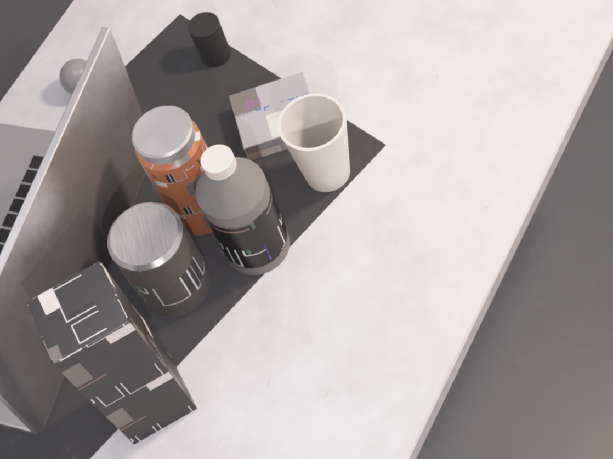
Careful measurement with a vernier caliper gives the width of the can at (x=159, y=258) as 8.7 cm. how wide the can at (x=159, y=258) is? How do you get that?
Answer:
True span ≈ 8.7 cm (given)
Answer: 8.7 cm
